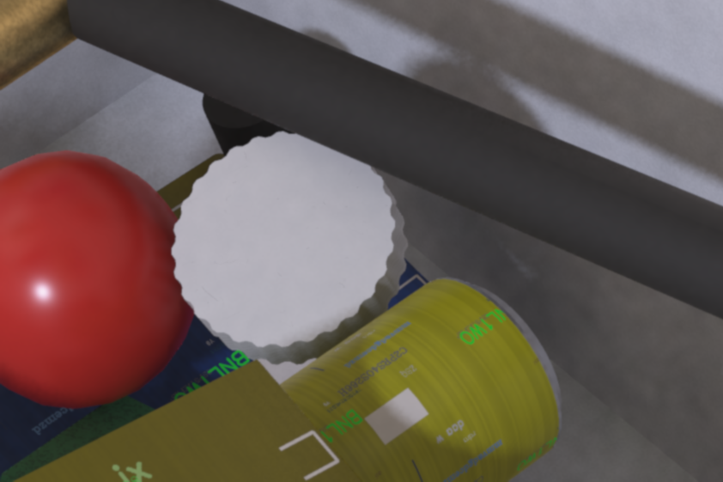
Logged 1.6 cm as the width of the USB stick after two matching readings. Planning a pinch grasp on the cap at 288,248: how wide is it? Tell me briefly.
Something like 6 cm.
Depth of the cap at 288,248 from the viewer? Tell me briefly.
About 82.9 cm.
